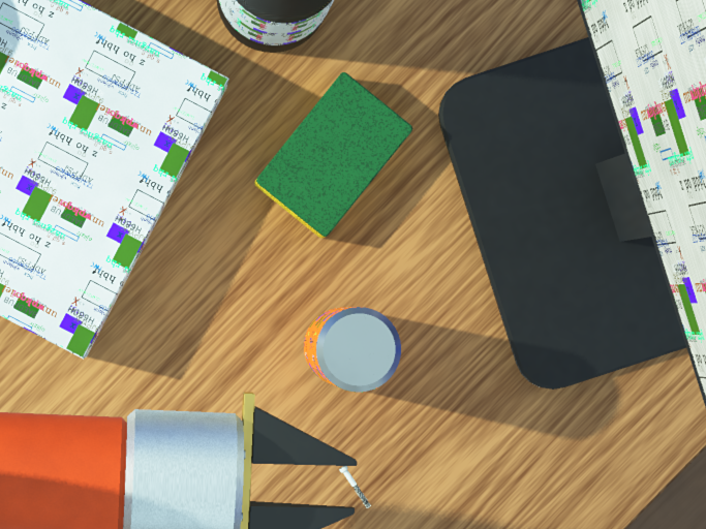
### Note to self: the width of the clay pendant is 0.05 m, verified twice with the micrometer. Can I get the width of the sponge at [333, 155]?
I'd estimate 0.06 m.

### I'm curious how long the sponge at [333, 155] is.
Around 0.09 m, longest side.

